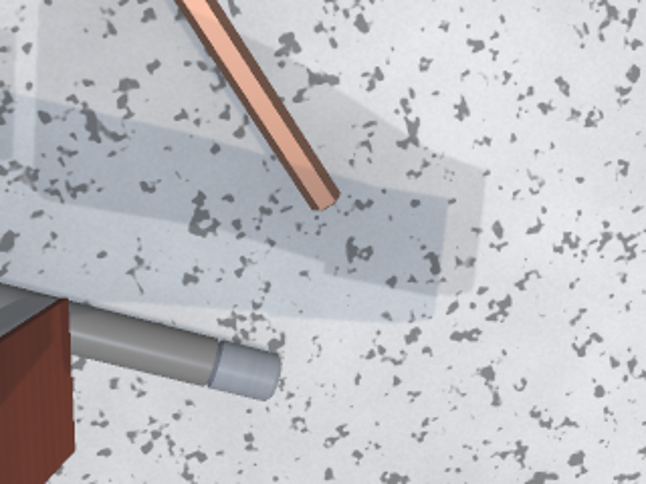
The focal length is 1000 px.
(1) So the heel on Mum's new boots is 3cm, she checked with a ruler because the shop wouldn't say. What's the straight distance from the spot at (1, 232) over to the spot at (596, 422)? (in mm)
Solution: approx. 125 mm
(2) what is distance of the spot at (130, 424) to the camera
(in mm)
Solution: approx. 201 mm
